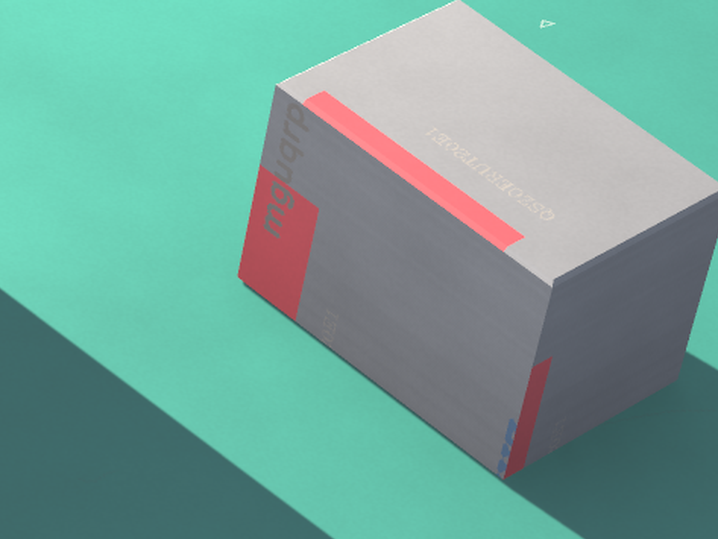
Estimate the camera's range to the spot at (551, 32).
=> 34.9 in.
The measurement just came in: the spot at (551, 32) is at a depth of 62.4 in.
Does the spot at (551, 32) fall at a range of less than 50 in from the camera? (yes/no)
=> No.
